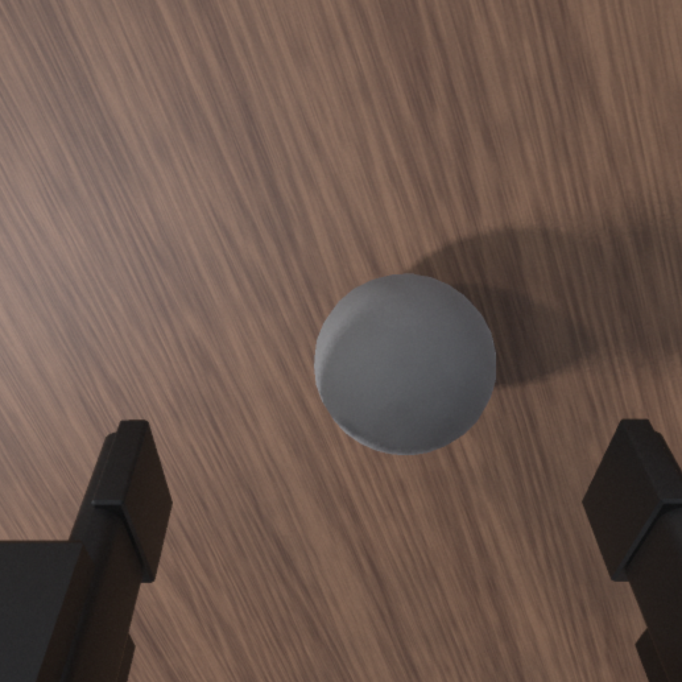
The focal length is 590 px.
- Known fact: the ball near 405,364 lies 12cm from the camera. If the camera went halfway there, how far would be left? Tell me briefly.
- It works out to 6cm.
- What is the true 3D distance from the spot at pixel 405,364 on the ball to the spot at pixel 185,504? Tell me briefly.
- 11.8cm
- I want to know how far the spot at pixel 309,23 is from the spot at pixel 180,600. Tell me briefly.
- I get 19.8cm.
